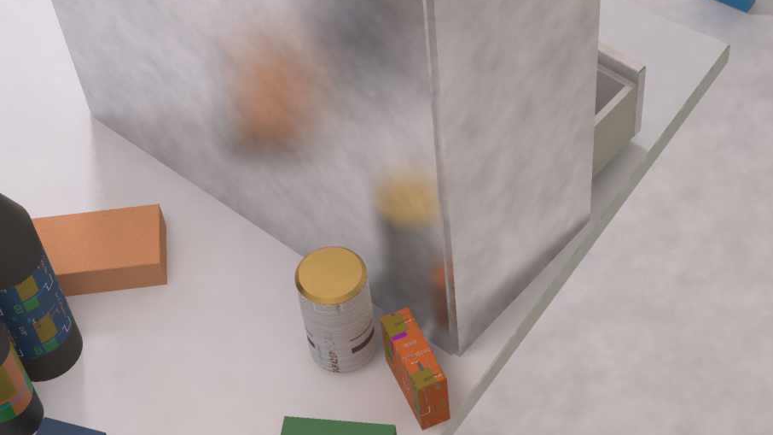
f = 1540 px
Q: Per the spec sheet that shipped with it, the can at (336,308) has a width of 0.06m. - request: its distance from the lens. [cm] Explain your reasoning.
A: Actual span = 6.0 cm (from the question)
Edge pixels: (302, 316), (371, 302)
Apparent span = √((371 − 302)² + (316 − 302)²) = 70 px
Depth = focal length × actual span / apparent span = 1540 × 6.0 / 70 = 132.0 cm
